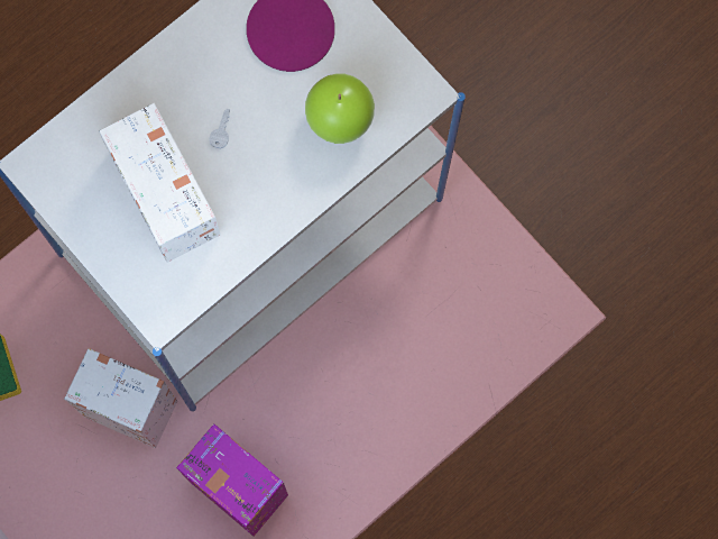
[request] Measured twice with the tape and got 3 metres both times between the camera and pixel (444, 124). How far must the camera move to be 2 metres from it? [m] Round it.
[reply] 1 metre
